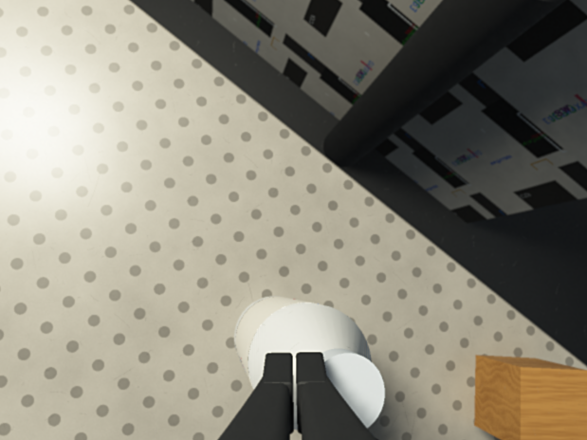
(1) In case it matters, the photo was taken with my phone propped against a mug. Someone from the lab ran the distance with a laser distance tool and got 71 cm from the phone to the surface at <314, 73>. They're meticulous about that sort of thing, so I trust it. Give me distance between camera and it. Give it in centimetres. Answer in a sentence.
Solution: The camera is 71 cm from the surface at <314, 73>.
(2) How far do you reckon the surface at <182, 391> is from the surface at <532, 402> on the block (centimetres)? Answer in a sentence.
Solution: It comes to 18.7 cm.
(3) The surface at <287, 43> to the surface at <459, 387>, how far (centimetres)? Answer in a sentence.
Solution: It comes to 55.6 cm.
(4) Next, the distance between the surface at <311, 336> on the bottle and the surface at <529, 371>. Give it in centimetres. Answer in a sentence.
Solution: I get 15.7 cm.
